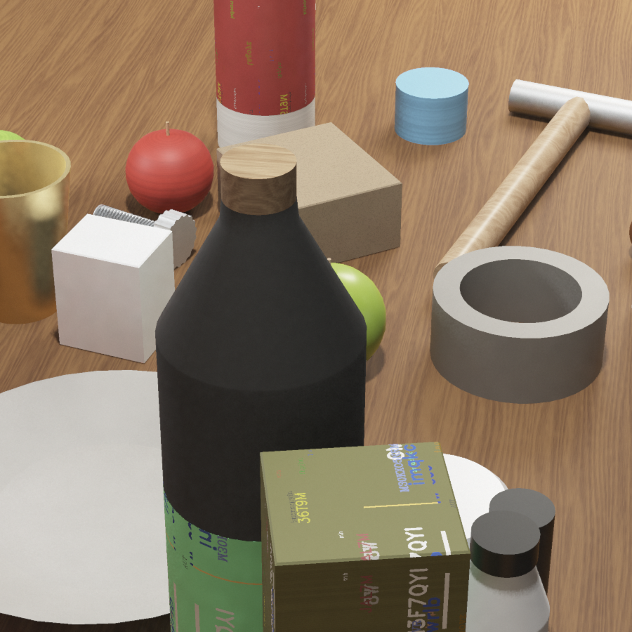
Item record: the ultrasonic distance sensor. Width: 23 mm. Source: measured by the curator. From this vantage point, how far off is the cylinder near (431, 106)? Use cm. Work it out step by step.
True size ≈ 5.5 cm
Endpoints: (395, 105), (467, 107)
Size in pixels = √((467 − 395)² + (107 − 105)²) = 72 px
Focal length ≈ 1790 px
Depth = focal length × true size ÷ size in pixels = 1790 × 5.5 ÷ 72 = 136.7 cm
